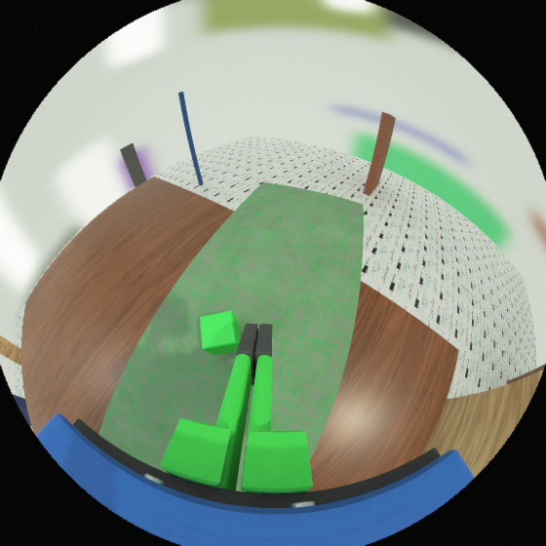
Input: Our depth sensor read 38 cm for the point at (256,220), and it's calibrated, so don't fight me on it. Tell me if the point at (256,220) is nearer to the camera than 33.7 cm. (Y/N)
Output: N
